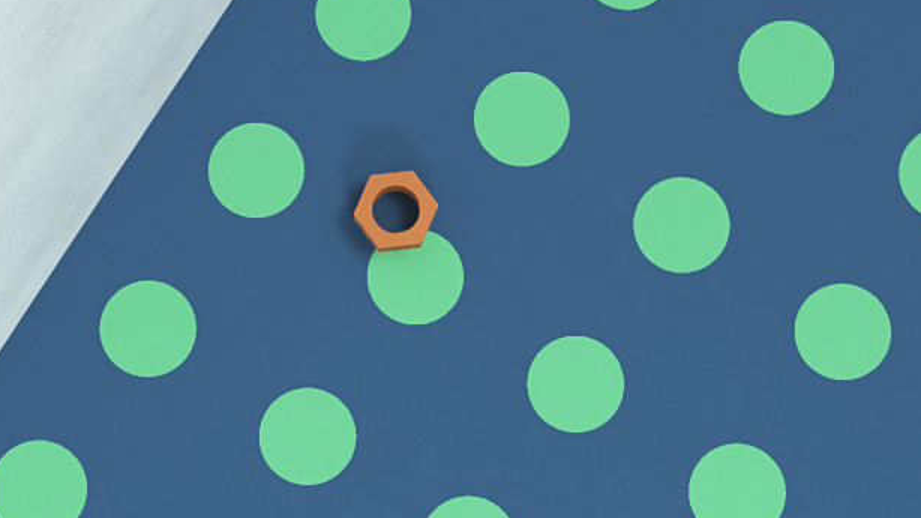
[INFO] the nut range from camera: 17.7 inches
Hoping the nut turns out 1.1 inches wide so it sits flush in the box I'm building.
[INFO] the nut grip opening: 0.5 inches
